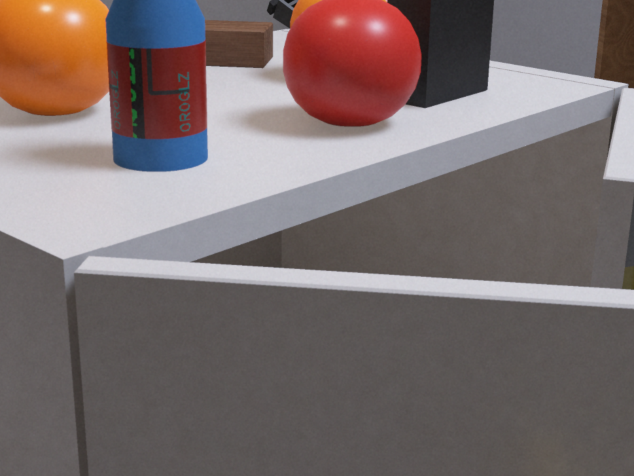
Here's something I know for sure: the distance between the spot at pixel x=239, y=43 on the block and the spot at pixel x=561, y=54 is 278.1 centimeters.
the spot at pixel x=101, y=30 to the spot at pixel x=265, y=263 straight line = 27.5 centimeters.
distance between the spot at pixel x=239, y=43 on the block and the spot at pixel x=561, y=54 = 278.1 centimeters.
